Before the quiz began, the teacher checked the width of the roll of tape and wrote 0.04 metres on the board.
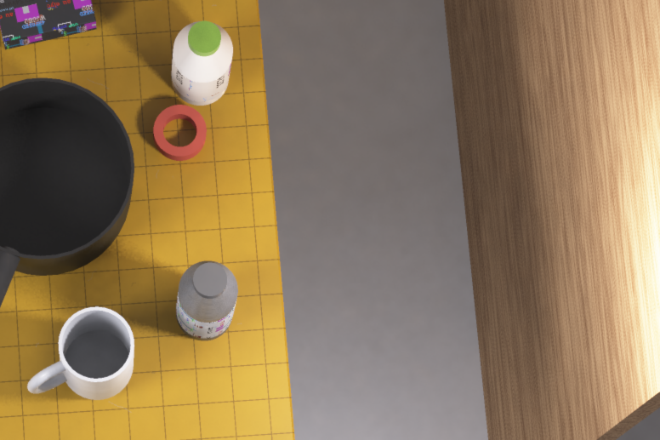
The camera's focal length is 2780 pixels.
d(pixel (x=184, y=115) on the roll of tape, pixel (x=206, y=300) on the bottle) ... 0.19 metres.
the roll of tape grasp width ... 0.04 metres.
